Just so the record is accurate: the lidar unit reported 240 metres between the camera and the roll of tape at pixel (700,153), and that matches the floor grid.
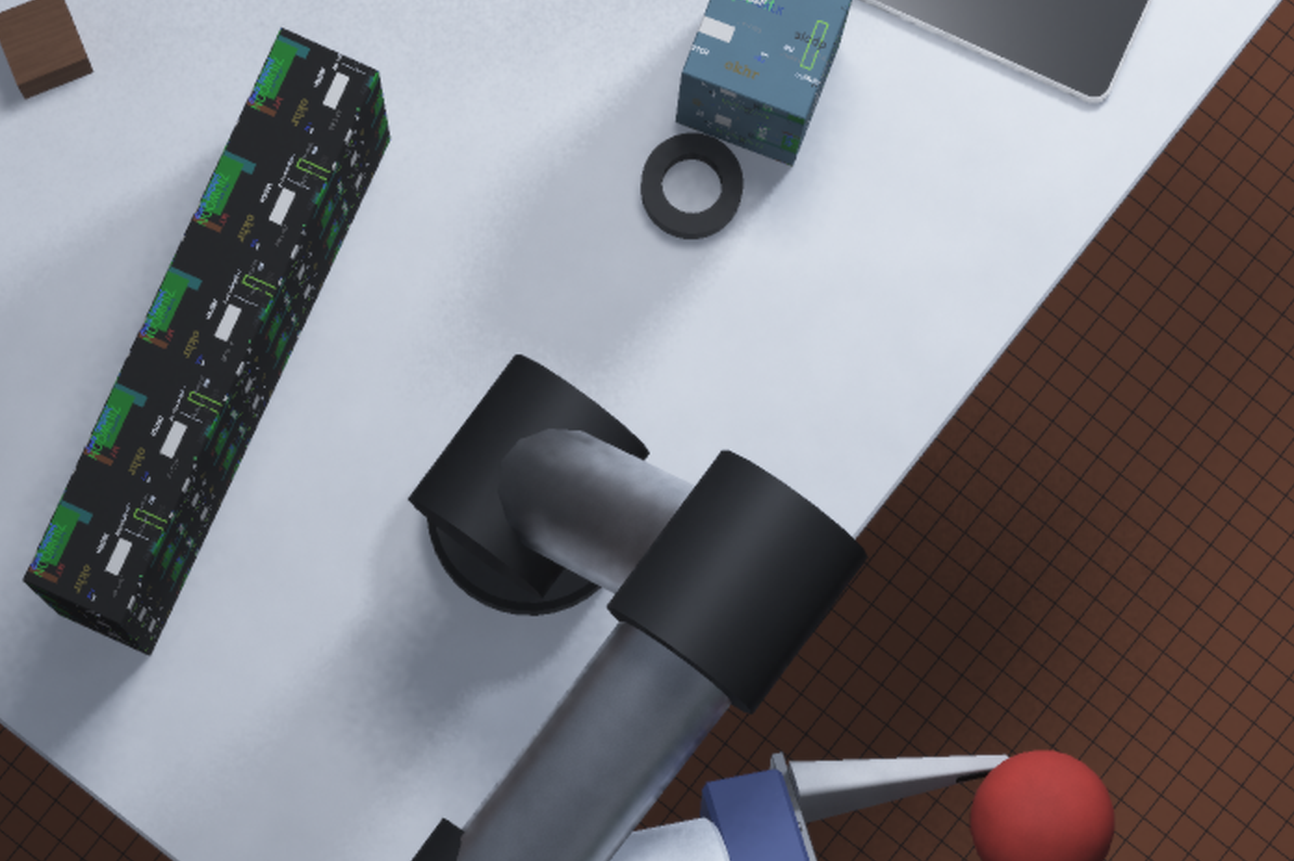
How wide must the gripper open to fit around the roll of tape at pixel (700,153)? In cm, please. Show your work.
240 metres can't be right, so I'll go by the picture.
Distance ≈ 270.2 cm
Opposite edges: (641, 185), (741, 185)
Span in the image = 741 - 641 = 100 px
Focal length ≈ 5110 px
True span = distance · span in the image / focal length = 270.2 · 100 / 5110 = 5.3 cm
